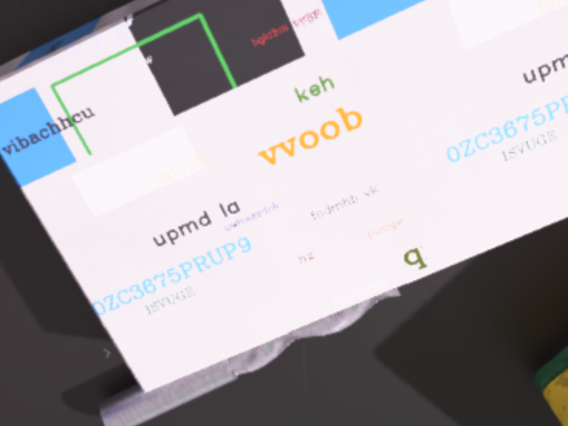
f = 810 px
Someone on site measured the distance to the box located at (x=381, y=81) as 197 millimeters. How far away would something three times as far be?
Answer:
591 millimeters
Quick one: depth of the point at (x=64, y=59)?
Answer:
187 millimeters
